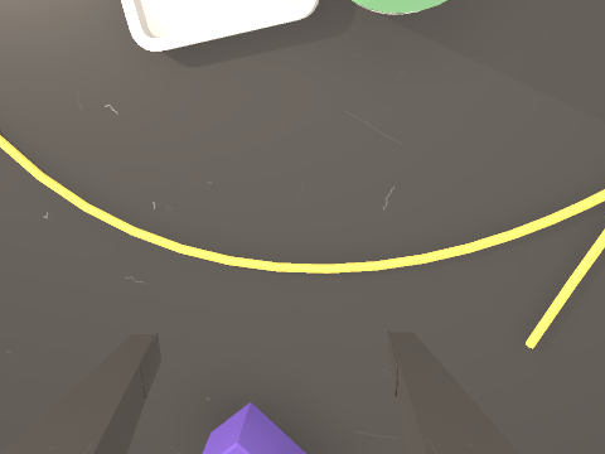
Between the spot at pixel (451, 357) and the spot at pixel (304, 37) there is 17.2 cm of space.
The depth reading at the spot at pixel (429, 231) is 26.8 cm.
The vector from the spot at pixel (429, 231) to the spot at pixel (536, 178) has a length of 5.2 cm.
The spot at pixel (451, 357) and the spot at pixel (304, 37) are 17.2 cm apart.
